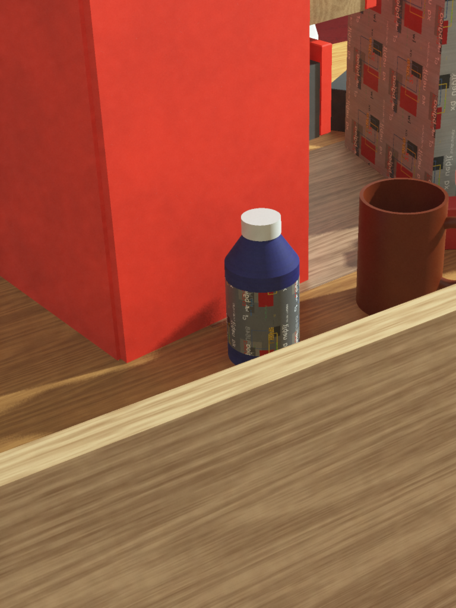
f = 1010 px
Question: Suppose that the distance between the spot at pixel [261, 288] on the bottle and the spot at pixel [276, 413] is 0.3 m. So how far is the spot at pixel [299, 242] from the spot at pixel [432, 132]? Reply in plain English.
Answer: 0.206 m

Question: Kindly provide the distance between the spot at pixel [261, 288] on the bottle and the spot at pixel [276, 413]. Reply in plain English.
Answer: 0.3 m

